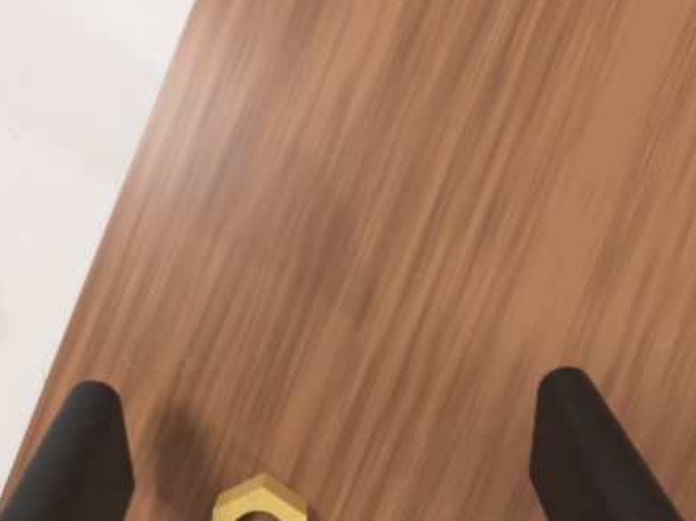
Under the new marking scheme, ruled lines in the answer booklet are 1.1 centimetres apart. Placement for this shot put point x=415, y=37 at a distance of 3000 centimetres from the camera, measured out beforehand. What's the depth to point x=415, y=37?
That 3000 centimetres doesn't fit this picture. I'd estimate 13 centimetres.
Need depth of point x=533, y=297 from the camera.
13.2 centimetres.
